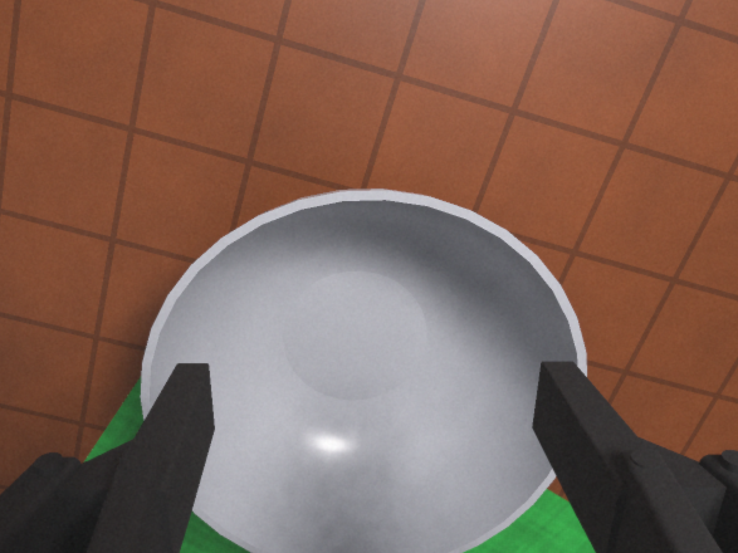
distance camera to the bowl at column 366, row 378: 27.5 cm
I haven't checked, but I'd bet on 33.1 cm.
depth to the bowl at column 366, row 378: 27.5 cm
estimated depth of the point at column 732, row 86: 24.8 cm
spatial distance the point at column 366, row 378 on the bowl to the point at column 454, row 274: 6.1 cm
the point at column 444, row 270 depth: 25.3 cm
